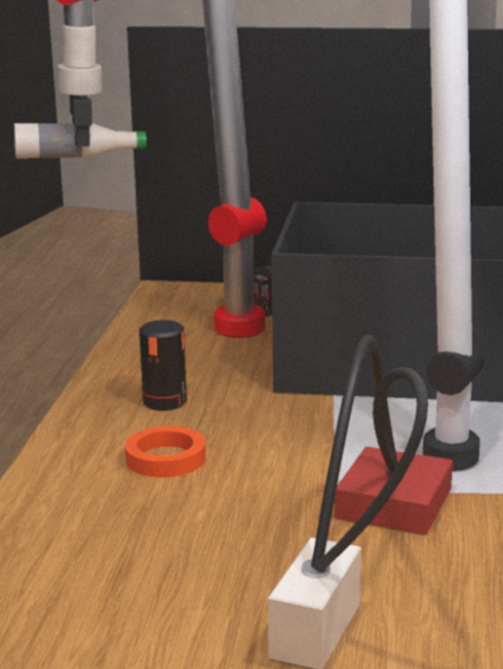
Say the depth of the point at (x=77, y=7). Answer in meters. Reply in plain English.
That's 2.1 meters.

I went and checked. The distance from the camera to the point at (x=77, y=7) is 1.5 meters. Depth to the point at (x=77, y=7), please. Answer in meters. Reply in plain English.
1.5 meters.

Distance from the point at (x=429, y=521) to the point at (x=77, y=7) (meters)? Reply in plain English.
Straight line: 0.81 meters.

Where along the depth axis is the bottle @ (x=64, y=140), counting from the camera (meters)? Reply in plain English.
It's 1.56 meters away.

